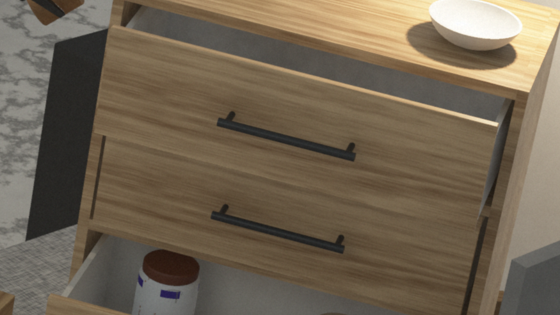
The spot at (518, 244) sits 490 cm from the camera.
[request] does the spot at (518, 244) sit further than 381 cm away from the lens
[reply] Yes.
